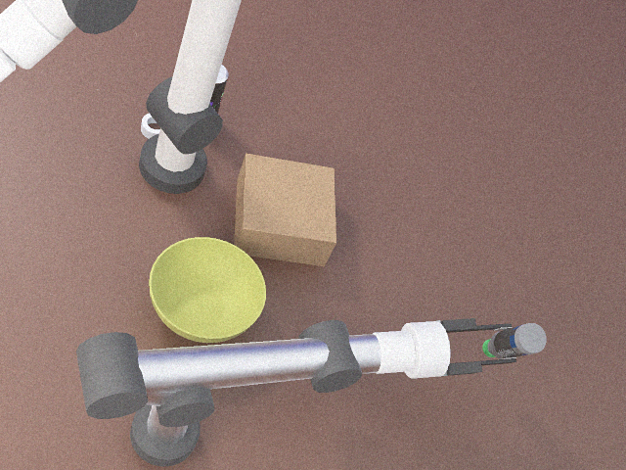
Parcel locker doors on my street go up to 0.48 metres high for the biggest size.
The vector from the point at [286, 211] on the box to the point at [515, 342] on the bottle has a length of 0.4 metres.
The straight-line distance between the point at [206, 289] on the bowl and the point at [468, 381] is 0.5 metres.
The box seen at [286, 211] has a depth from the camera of 1.5 metres.
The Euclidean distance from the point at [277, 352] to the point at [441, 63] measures 1 metre.
